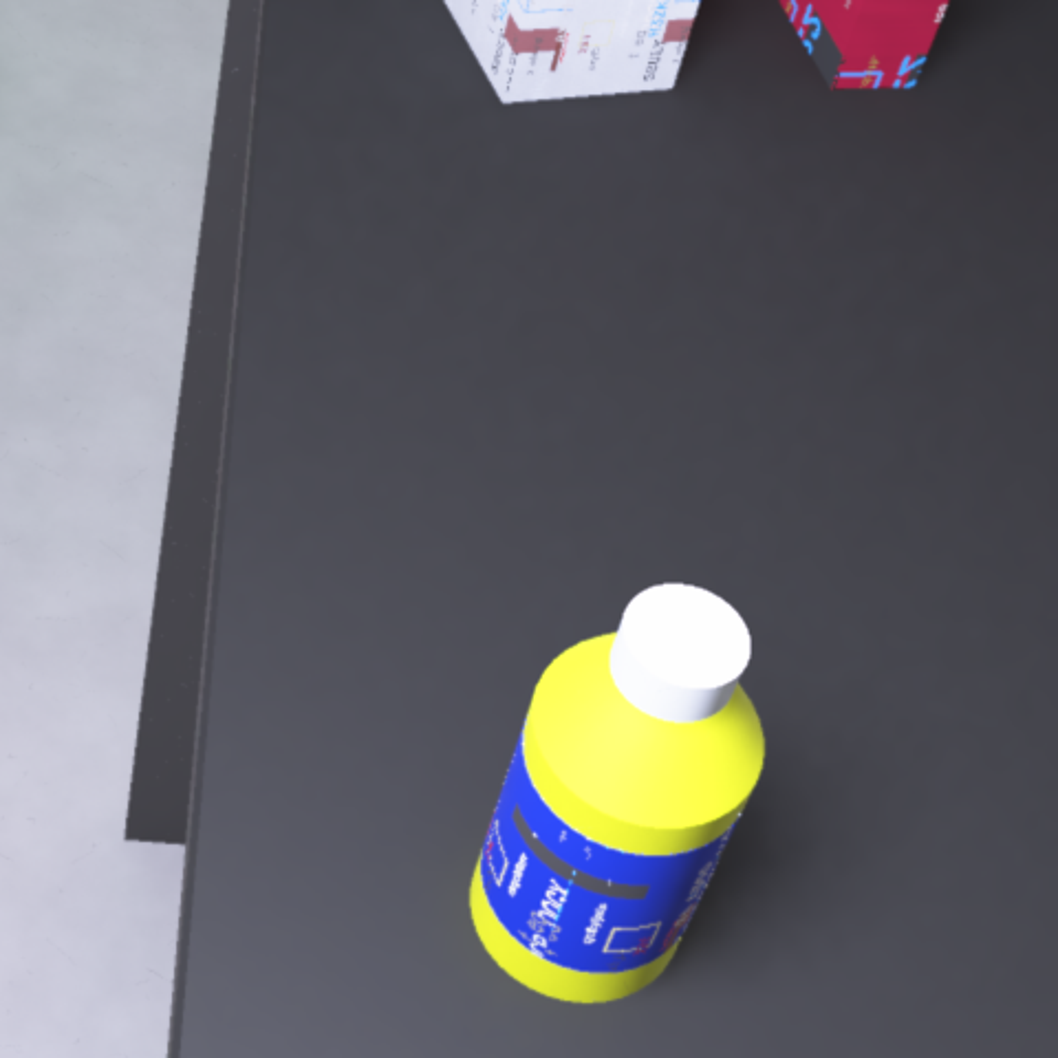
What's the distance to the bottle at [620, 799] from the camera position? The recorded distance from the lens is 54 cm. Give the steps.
Depth = 54.0 cm (from the question)
No estimate is needed, so the answer is 54.0 cm.
